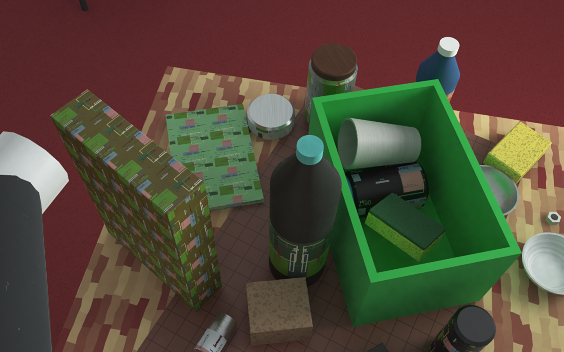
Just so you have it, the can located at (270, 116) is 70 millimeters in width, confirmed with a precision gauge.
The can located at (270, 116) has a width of 70 millimeters.
